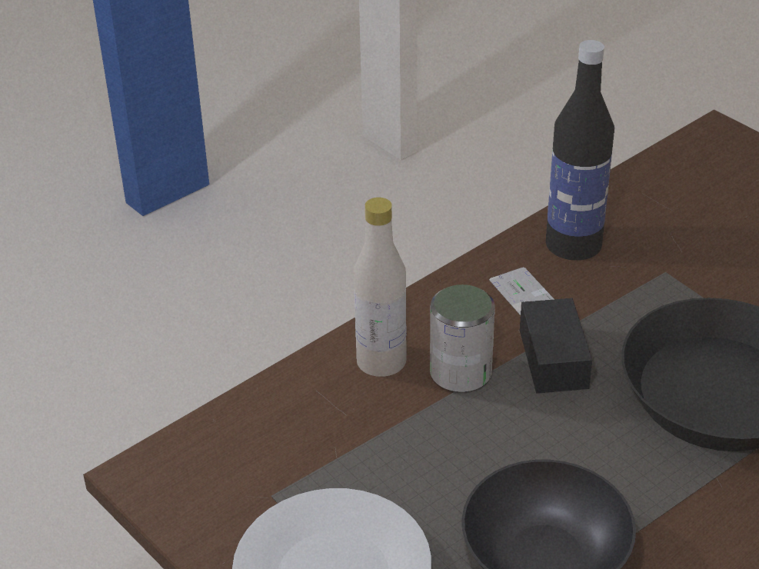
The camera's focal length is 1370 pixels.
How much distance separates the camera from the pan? 1.64 m
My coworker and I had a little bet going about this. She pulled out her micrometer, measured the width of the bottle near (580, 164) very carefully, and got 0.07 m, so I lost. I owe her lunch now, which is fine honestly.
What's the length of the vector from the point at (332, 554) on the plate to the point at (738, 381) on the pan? 0.5 m
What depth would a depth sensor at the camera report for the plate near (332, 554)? 1.34 m
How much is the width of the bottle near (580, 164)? 0.07 m
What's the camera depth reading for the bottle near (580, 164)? 1.62 m
